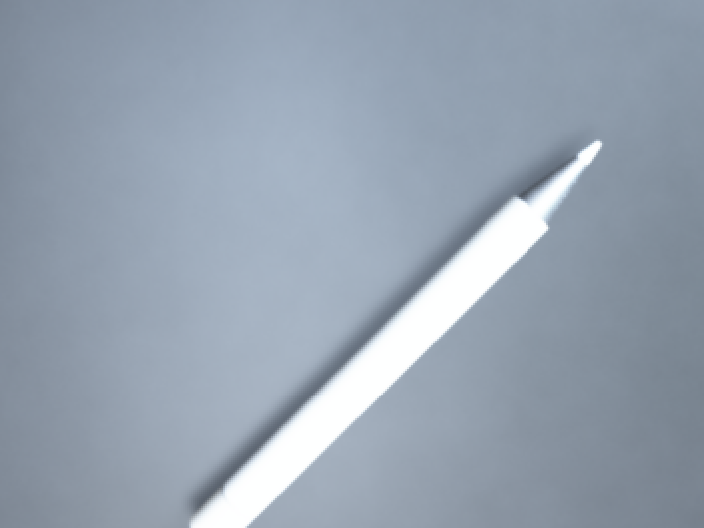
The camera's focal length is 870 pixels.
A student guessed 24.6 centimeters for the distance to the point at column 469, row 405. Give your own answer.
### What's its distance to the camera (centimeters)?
21.7 cm

